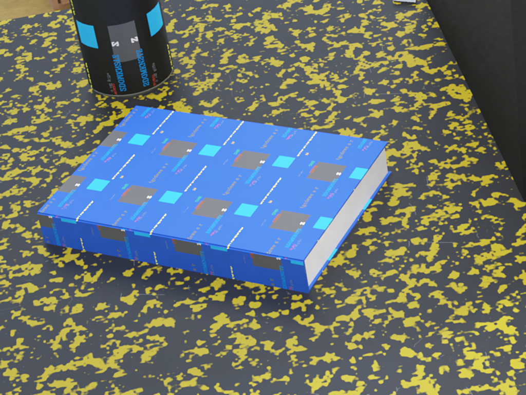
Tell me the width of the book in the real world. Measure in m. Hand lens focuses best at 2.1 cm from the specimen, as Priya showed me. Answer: 0.201
